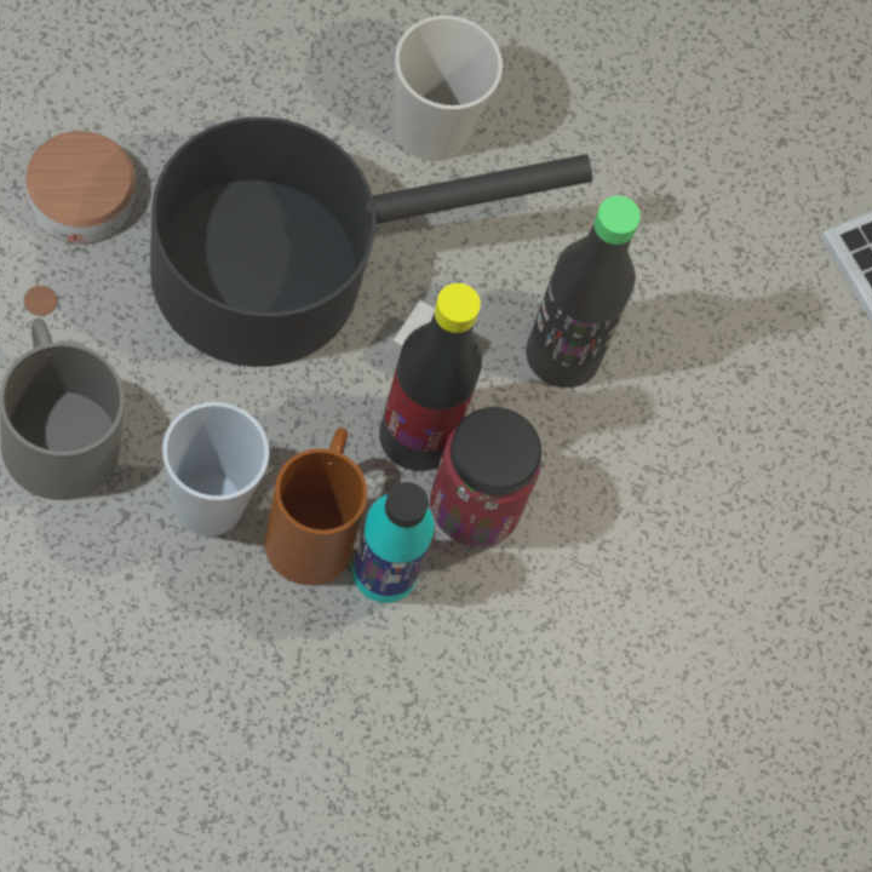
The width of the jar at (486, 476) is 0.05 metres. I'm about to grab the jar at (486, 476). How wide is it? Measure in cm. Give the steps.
Actual span ≈ 5.0 cm (your figure)
So the width is 5.0 cm.
